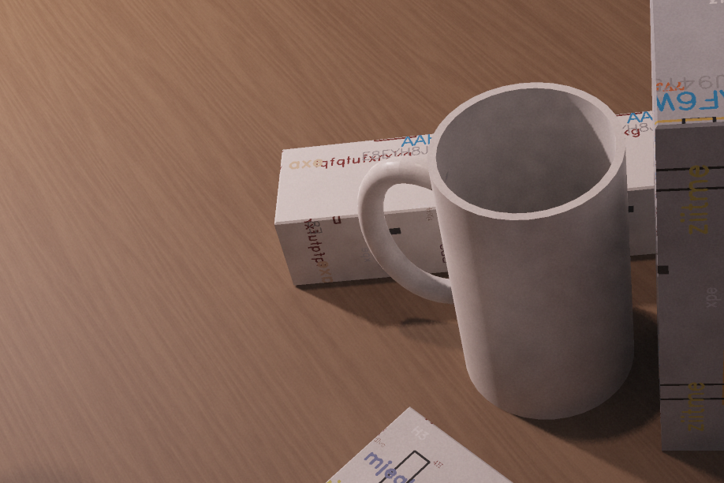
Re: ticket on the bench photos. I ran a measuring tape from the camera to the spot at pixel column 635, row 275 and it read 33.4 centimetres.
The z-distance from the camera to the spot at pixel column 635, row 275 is 33.4 centimetres.
